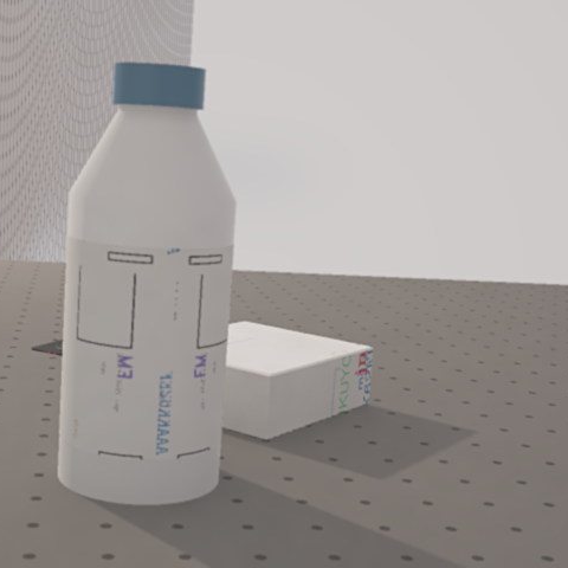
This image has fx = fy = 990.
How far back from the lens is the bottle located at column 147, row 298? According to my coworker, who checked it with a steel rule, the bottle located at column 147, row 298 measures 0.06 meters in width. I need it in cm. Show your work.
Actual span ≈ 6.0 cm (as stated)
Edges: (65, 280), (229, 287)
Apparent span = sqrt((229 - 65)^2 + (287 - 280)^2) = 164 px
Depth = focal length * actual span / apparent span = 990 * 6.0 / 164 = 36.2 cm
